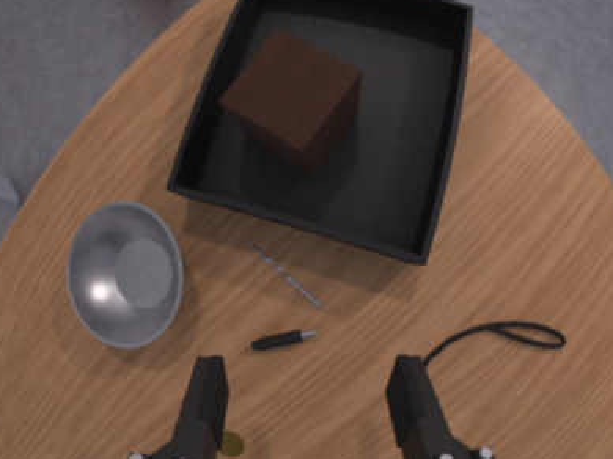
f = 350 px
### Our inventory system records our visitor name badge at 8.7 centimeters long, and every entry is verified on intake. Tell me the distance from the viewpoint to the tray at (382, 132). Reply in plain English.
The distance between the lens and the tray at (382, 132) is 23.9 centimeters.

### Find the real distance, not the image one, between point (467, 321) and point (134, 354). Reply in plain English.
The direct distance between point (467, 321) and point (134, 354) works out to 25.9 centimeters.

